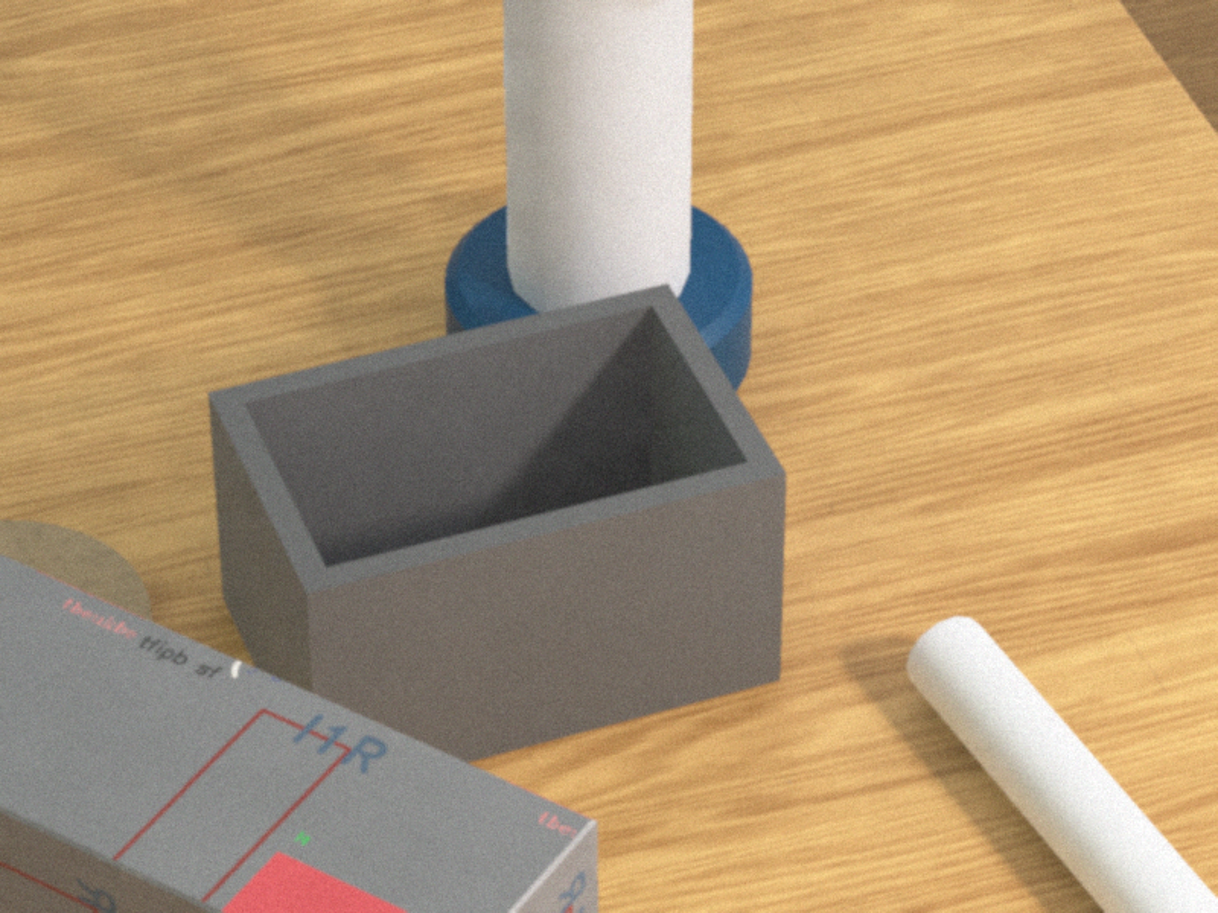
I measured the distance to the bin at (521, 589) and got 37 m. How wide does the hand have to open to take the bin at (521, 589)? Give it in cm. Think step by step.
37 m can't be right, so I'll go by the picture.
Depth ≈ 134.5 cm
Opposite edges: (456, 333), (553, 740)
Size in pixels = √((553 - 456)² + (740 - 333)²) = 418 px
Focal length ≈ 4770 px
Real size = depth · size in pixels / focal length = 134.5 · 418 / 4770 = 11.8 cm
